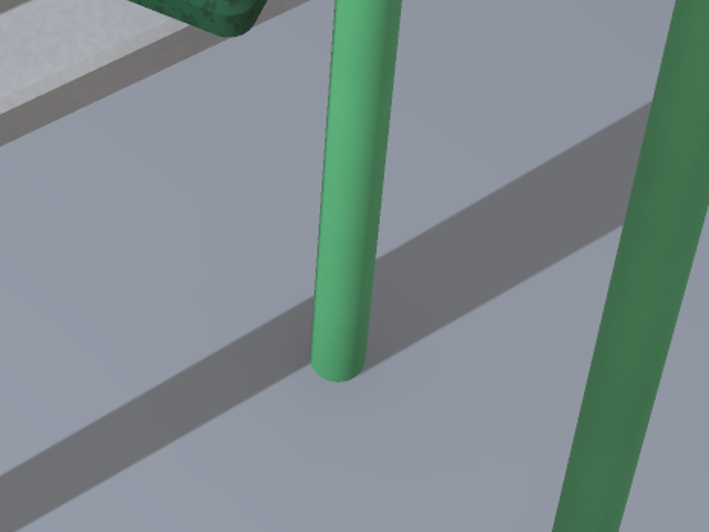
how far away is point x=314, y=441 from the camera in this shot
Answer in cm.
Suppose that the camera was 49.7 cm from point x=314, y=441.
According to the information above, 49.7 cm.
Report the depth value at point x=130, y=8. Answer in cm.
25.5 cm from the camera.
